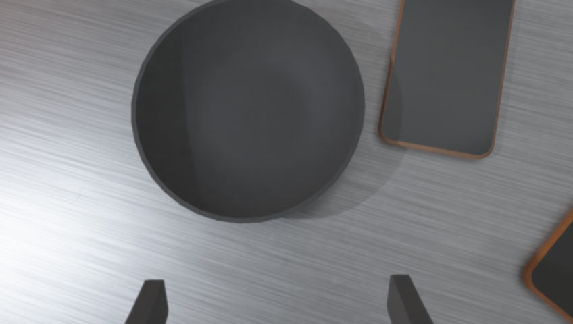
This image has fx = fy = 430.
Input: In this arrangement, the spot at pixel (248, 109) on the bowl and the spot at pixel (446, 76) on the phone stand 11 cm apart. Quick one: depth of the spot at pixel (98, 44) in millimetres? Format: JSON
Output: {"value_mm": 260}
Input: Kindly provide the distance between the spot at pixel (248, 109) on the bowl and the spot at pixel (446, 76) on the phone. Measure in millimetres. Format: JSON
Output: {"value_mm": 110}
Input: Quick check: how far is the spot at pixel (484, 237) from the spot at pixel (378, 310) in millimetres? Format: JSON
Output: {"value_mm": 68}
